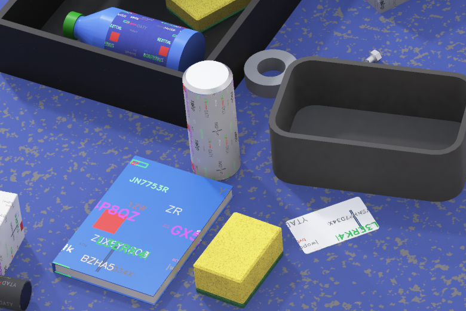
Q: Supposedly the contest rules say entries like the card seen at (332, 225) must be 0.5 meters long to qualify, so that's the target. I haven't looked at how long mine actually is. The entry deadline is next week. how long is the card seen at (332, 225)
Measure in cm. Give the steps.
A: Distance ≈ 296.9 cm
Opposite edges: (295, 238), (369, 212)
Size in pixels = √((369 - 295)² + (238 - 212)²) = 78 px
Focal length ≈ 2810 px
Physical size = distance × size in pixels / focal length = 296.9 × 78 / 2810 = 8.2 cm
